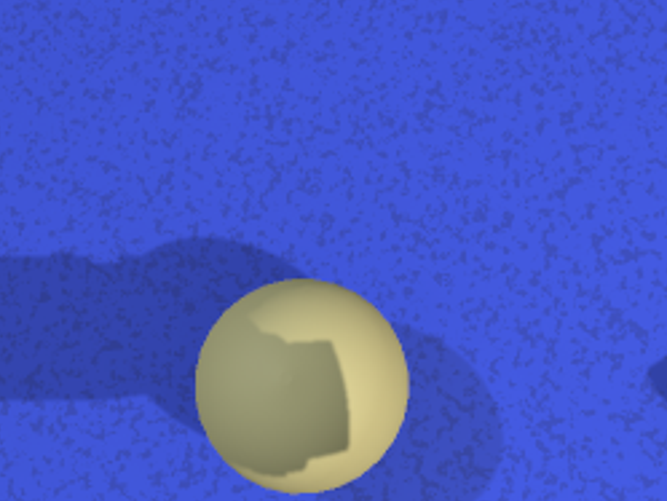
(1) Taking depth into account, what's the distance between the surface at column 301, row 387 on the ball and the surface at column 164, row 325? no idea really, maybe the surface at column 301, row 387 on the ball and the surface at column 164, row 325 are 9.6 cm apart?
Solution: approximately 7.6 cm
